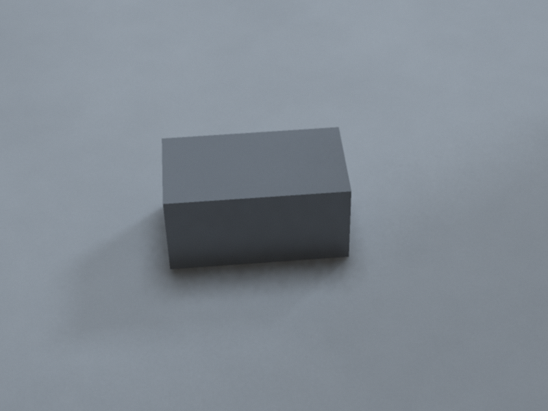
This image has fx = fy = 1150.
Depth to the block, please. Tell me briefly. I'd say 36.1 cm.
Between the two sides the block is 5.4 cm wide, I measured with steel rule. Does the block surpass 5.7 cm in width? no
